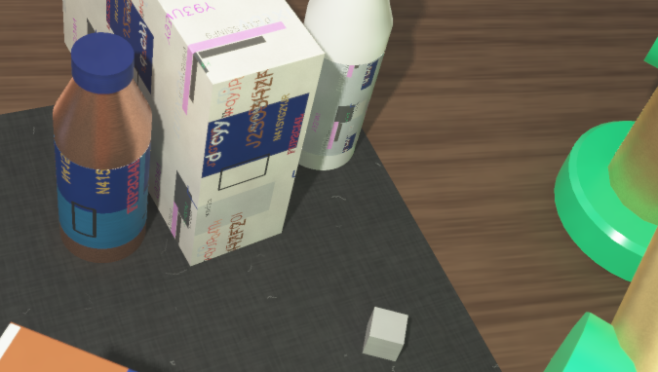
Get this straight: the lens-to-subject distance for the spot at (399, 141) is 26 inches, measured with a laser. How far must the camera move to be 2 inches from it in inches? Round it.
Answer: 24 inches.
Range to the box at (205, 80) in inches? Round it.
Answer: Around 18 inches.
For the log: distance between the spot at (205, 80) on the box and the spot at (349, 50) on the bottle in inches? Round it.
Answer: Around 5 inches.
